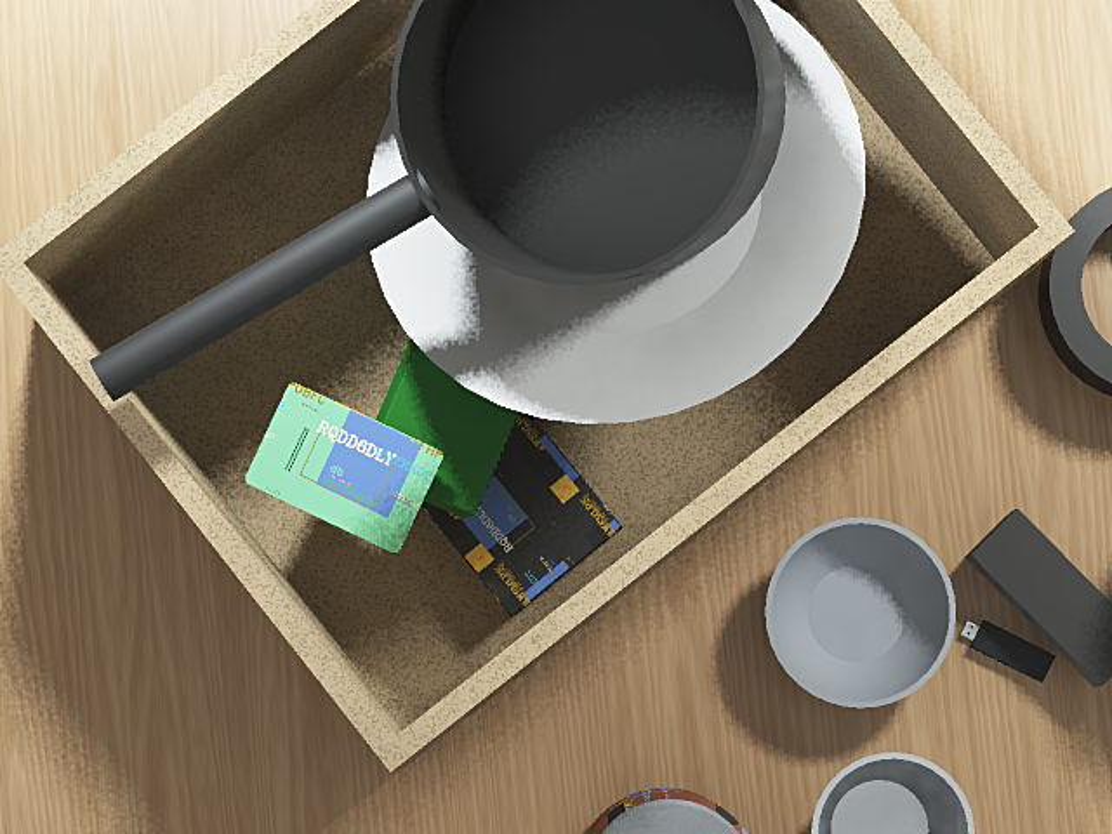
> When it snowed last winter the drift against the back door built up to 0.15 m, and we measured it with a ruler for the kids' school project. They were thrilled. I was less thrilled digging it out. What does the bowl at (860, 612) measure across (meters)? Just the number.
0.09
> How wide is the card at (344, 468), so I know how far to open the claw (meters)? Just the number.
0.05
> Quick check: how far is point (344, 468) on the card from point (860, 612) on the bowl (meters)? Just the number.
0.27
